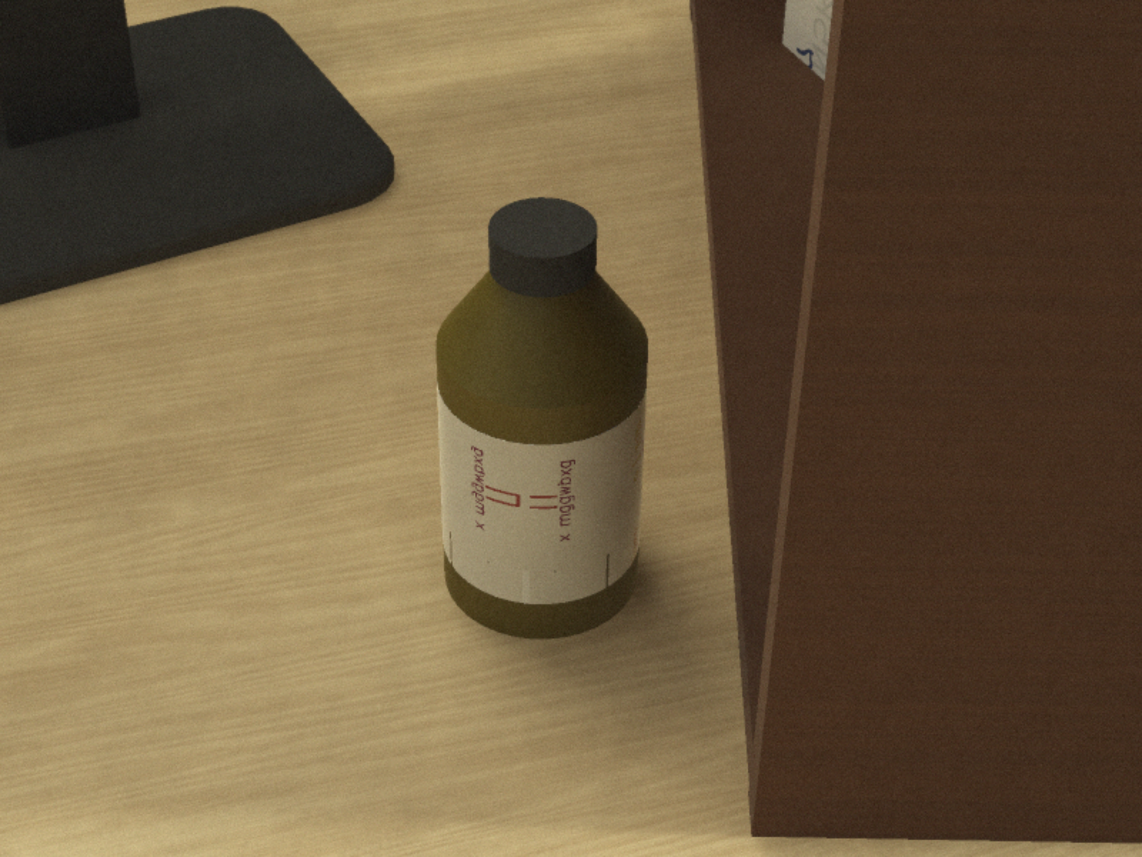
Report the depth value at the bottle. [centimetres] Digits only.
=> 54.9
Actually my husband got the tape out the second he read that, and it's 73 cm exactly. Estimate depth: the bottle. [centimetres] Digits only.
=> 73
